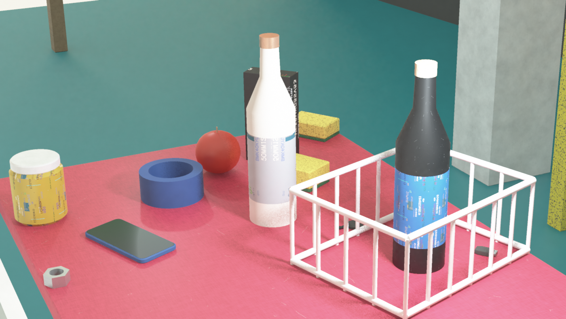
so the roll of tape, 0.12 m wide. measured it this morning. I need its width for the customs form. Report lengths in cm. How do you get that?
Physical size = 12.0 cm (your figure)
So the width is 12.0 cm.
